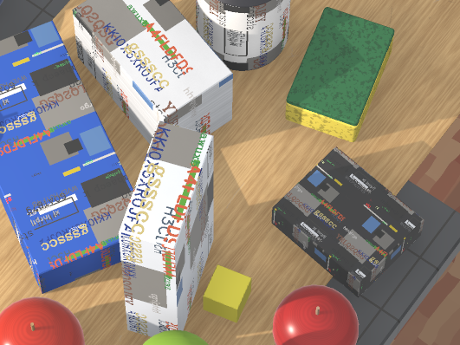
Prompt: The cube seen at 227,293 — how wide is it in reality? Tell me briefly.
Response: About 0.03 m across.

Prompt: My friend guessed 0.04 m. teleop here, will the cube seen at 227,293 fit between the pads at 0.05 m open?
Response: Yes.

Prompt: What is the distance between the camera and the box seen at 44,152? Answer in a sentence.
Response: It's roughly 1.61 m from the lens.

